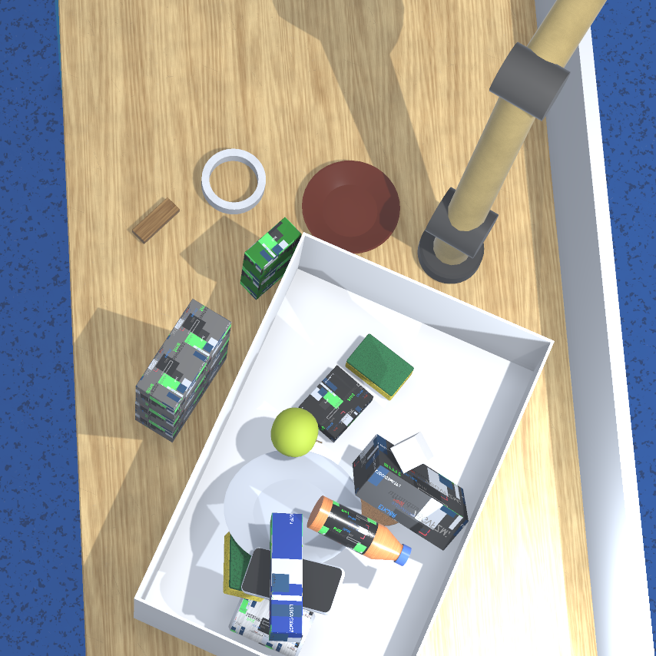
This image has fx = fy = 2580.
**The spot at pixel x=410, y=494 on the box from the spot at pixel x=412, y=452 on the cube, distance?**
They're about 0.06 m apart.

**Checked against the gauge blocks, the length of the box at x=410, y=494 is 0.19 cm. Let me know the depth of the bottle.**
Approximately 3.7 m.

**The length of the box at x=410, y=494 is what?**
About 0.19 m, going by the photo. Is 0.19 cm a typo?

